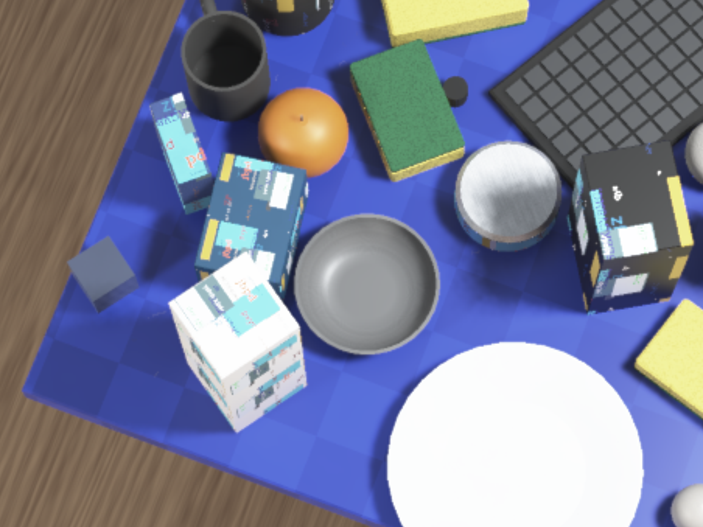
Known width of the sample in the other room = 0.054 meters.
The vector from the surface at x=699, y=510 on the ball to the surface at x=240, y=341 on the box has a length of 0.4 meters.
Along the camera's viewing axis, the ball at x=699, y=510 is 2 meters out.
